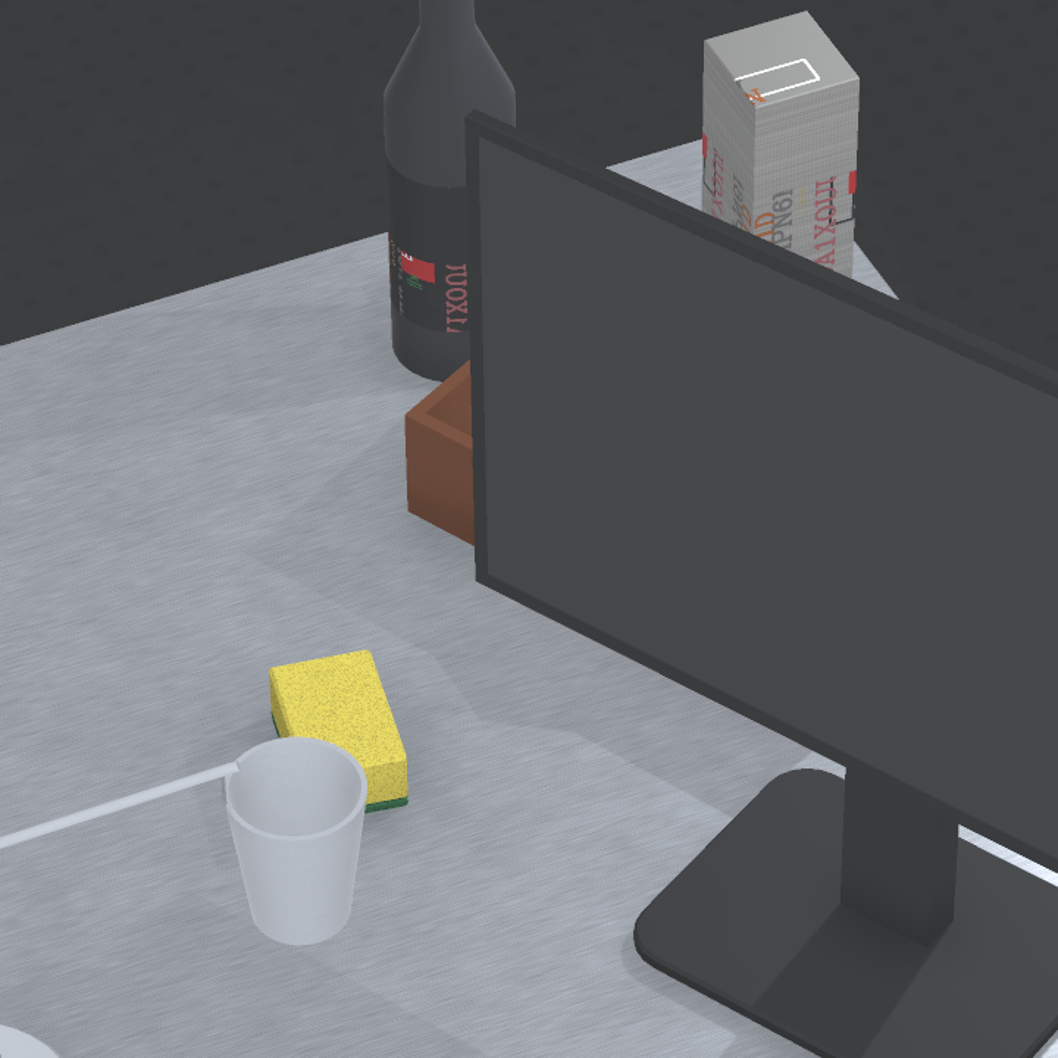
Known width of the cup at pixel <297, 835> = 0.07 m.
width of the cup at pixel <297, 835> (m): 0.07
